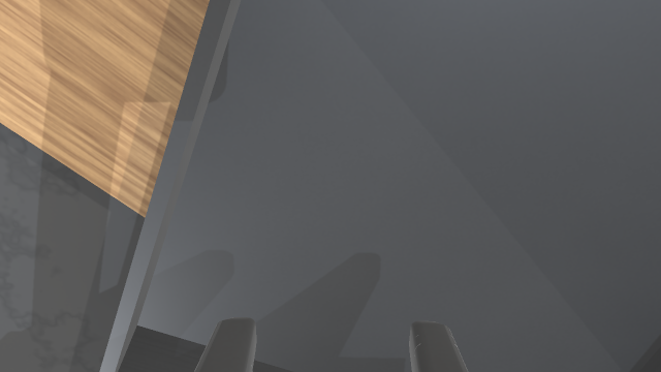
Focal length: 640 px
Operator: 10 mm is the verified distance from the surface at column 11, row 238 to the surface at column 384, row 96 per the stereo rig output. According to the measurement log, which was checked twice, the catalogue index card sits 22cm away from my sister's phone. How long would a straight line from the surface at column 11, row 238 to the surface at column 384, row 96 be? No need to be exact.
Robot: About 10cm, going by the photo. Is 10 mm a typo?
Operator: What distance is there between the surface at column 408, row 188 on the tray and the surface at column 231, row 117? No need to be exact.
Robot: 4cm
